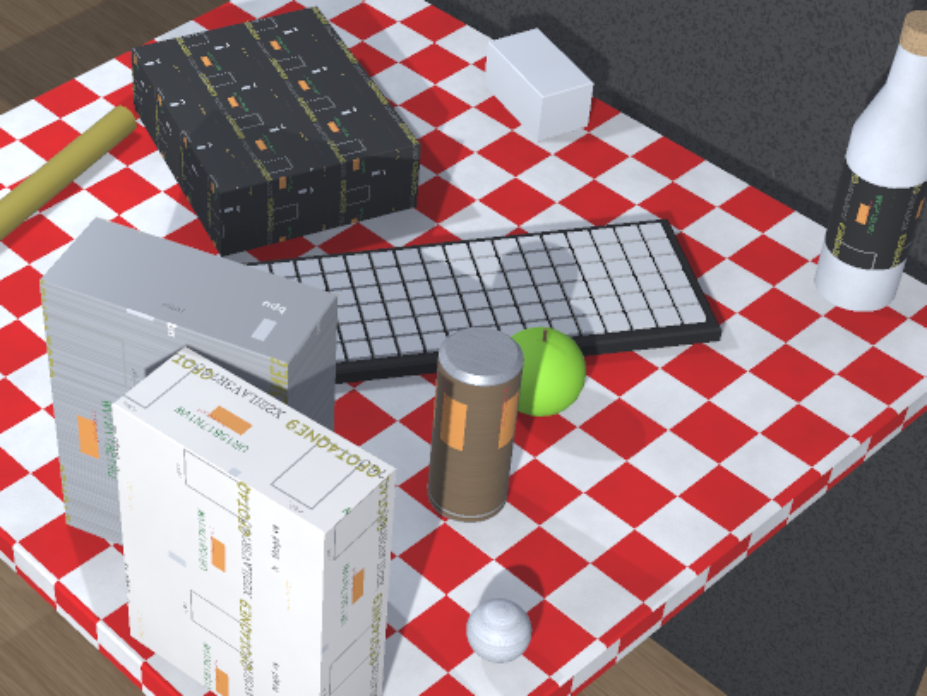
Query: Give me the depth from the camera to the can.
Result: around 1.21 m
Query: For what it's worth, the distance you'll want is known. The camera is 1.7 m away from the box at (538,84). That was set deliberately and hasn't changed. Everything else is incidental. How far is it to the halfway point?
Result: 0.85 m
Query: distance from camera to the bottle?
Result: around 1.47 m
